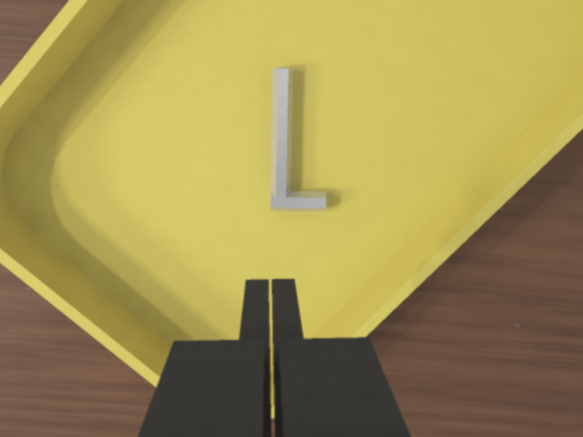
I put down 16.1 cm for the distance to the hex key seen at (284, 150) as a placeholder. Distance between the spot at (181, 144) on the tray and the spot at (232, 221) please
Approximately 4 cm.
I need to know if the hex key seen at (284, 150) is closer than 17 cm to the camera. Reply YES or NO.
NO.
